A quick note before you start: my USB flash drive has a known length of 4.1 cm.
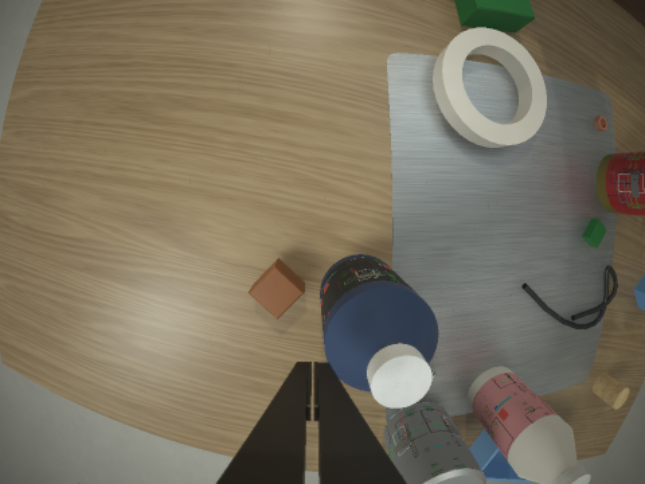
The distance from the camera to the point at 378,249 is 28.9 cm.
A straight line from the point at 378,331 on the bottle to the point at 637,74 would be 48.9 cm long.
